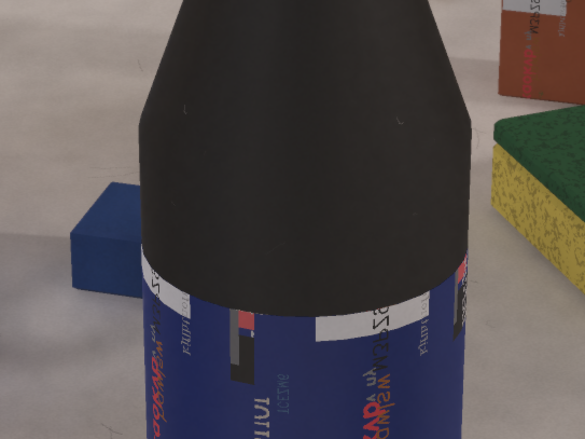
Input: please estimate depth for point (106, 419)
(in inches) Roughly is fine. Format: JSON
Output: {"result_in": 25}
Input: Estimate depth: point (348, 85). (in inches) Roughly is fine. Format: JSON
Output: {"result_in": 17}
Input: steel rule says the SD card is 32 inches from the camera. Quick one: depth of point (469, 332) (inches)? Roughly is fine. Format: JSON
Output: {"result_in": 27}
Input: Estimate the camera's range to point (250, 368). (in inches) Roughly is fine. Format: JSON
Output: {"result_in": 18}
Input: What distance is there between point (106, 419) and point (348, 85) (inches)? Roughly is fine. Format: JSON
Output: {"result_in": 9}
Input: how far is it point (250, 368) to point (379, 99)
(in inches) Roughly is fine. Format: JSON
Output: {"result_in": 2}
